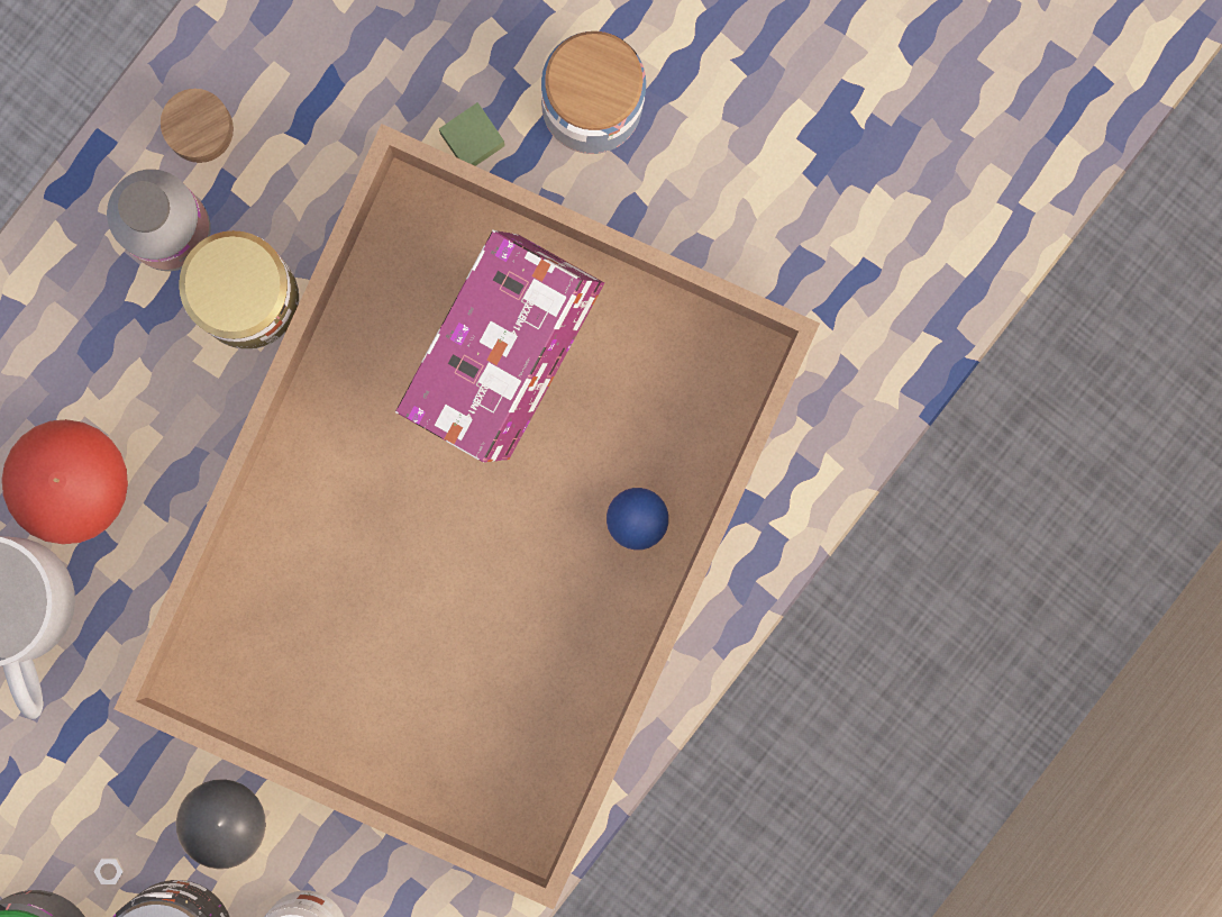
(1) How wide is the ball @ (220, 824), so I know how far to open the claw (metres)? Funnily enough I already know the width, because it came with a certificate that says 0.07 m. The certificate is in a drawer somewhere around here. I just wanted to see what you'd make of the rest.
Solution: 0.07 m.
